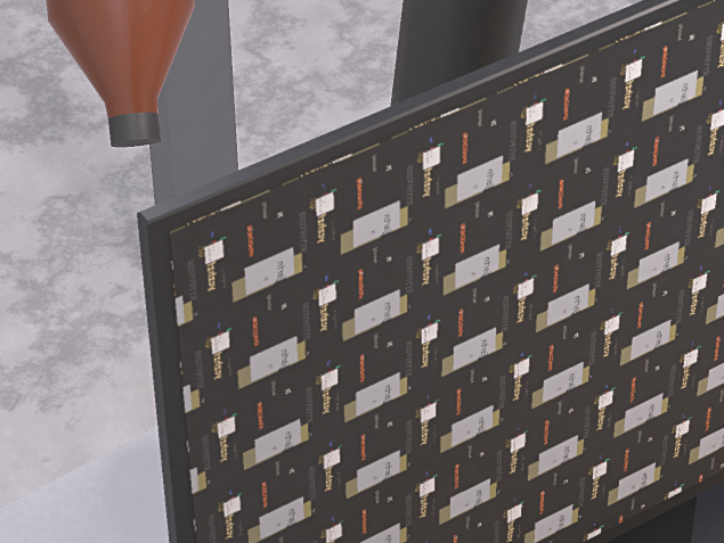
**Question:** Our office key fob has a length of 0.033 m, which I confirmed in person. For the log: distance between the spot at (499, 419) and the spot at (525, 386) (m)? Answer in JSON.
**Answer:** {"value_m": 0.02}

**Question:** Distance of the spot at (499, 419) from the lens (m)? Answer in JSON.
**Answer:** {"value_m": 1.146}

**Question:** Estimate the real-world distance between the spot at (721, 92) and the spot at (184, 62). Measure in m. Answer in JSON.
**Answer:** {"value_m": 1.475}

